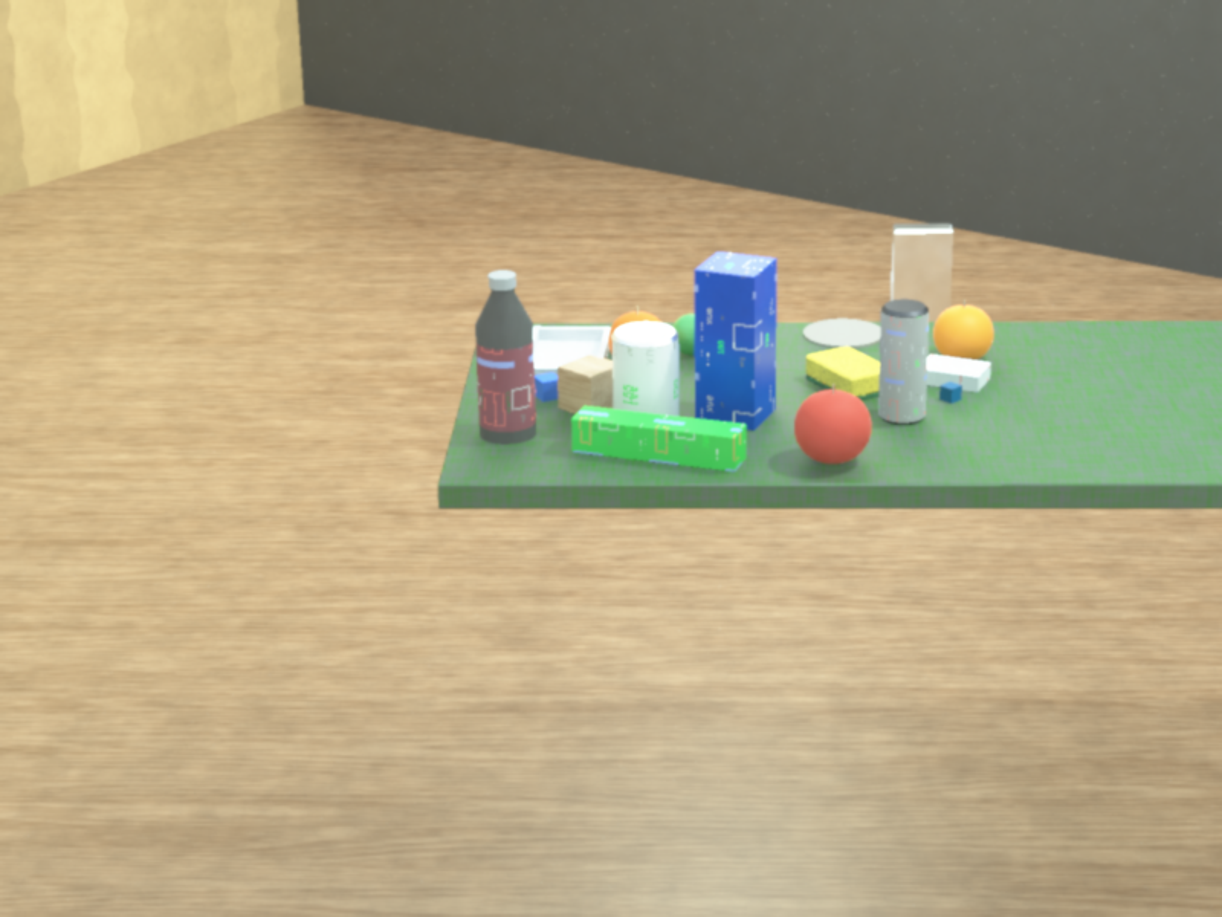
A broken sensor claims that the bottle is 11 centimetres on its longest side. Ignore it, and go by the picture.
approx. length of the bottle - 19 centimetres.
